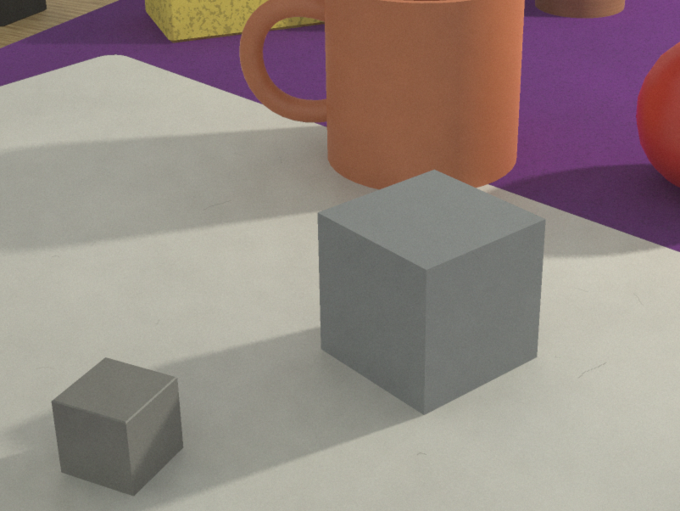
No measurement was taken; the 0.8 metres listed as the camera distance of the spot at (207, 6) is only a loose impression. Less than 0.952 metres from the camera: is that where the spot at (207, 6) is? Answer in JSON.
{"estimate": true}
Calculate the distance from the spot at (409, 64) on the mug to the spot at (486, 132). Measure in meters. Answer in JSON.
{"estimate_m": 0.046}
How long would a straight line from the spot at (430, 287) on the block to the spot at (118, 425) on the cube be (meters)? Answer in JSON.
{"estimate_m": 0.095}
